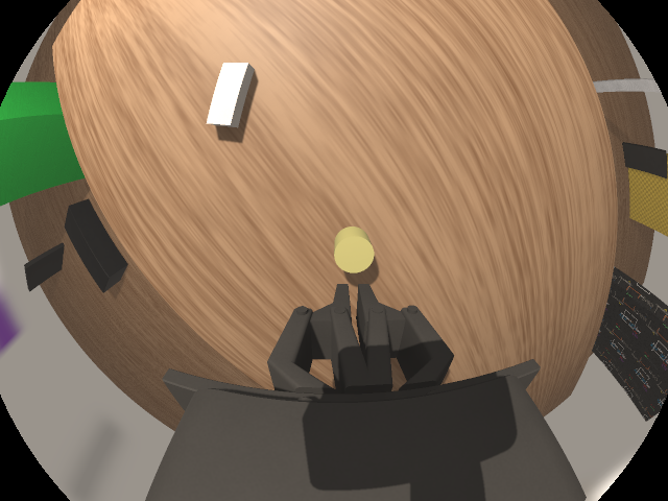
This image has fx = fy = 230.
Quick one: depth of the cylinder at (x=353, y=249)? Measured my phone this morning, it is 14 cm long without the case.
16.7 cm
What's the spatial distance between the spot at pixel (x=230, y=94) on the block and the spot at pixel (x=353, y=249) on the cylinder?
15.5 cm
